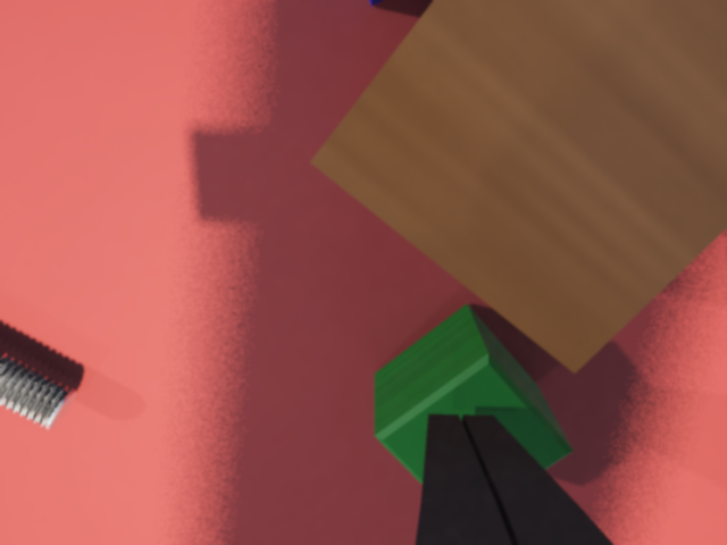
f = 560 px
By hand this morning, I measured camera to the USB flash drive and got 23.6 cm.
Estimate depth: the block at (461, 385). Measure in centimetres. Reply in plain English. 11.9 cm or so.
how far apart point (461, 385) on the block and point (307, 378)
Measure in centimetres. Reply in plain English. I get 5.2 cm.
